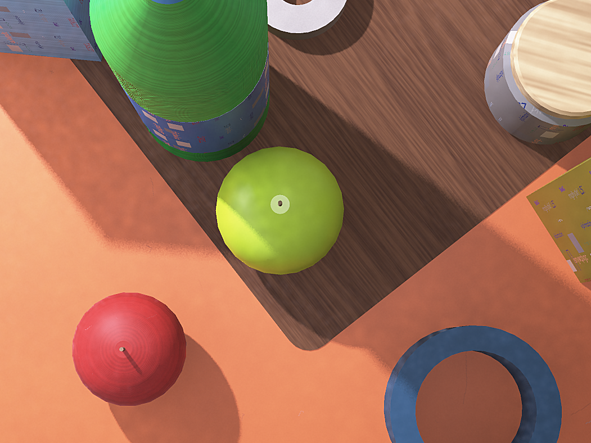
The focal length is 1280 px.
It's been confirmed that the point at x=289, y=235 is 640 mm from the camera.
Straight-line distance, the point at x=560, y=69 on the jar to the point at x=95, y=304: 262 mm.
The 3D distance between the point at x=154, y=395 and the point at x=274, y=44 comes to 204 mm.
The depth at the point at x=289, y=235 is 640 mm.
